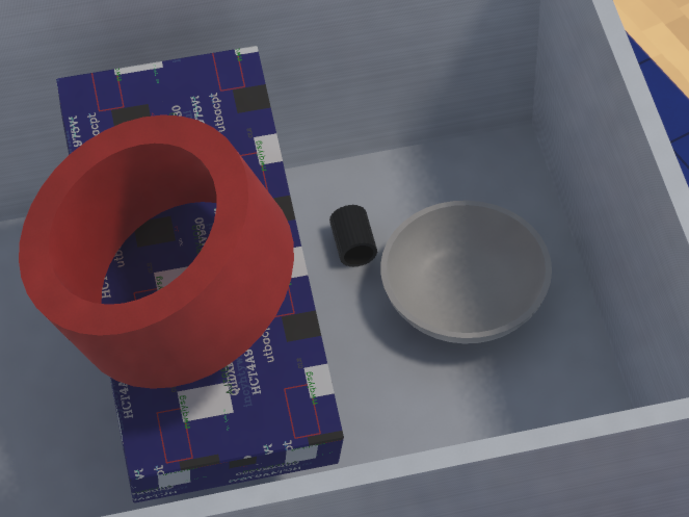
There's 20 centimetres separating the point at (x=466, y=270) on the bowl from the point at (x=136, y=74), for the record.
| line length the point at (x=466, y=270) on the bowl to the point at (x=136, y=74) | 20 centimetres |
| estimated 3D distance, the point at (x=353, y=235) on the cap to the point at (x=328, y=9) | 11.4 centimetres |
